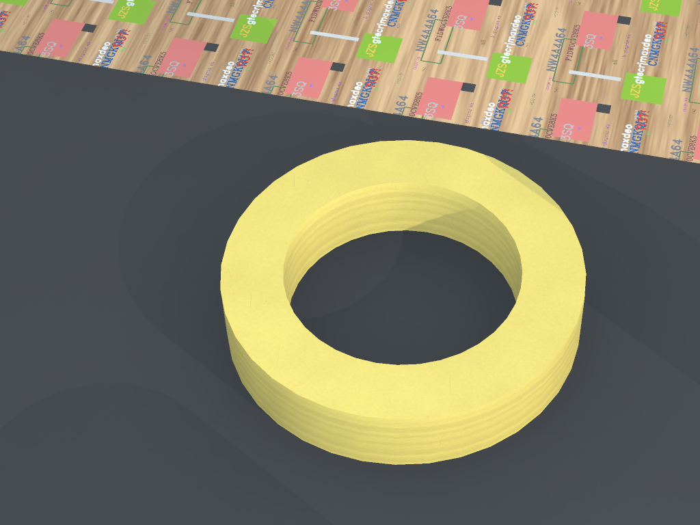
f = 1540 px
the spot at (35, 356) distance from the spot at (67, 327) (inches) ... 0.6
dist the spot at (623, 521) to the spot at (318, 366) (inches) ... 4
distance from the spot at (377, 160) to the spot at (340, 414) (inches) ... 4.1
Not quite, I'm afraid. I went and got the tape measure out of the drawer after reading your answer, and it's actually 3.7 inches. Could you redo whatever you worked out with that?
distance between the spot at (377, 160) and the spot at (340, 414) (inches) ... 3.7
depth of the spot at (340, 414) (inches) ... 16.3
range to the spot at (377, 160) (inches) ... 18.6
